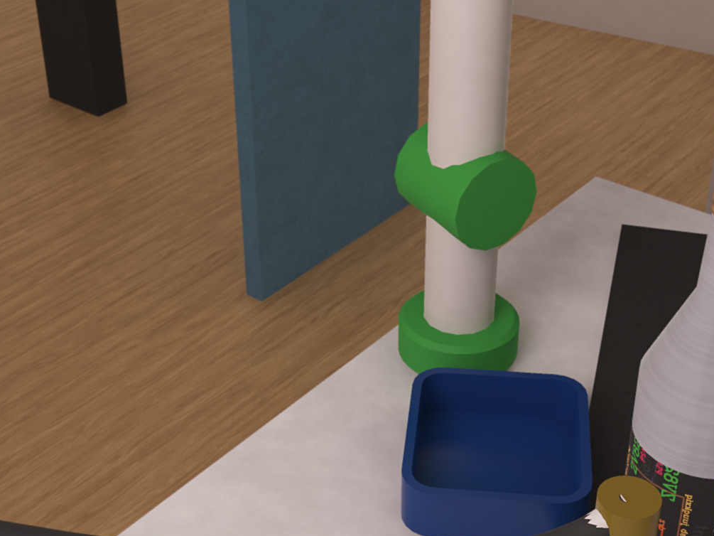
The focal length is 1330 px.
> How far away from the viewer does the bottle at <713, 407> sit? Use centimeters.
Approximately 65.3 cm
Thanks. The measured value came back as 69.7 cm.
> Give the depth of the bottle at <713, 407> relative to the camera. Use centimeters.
69.7 cm
